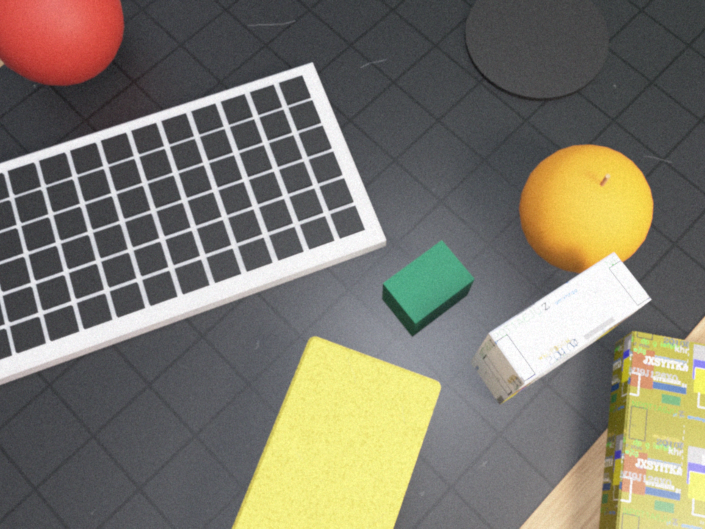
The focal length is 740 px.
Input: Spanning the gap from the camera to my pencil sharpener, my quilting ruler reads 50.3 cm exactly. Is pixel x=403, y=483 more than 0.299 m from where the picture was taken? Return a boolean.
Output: true
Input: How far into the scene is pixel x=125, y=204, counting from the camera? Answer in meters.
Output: 0.441 m
